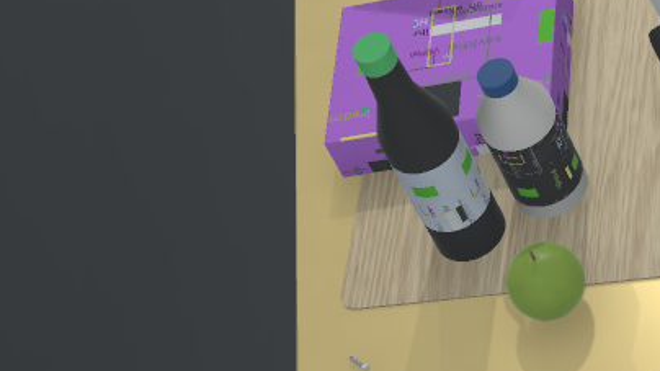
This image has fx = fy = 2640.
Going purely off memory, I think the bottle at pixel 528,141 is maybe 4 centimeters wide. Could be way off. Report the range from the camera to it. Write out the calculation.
Physical size ≈ 6.1 cm
Edges: (491, 154), (561, 119)
Apparent size = √((561 − 491)² + (154 − 119)²) = 78 px
Depth = focal length × physical size / apparent size = 2640 × 6.1 / 78 = 206.5 cm
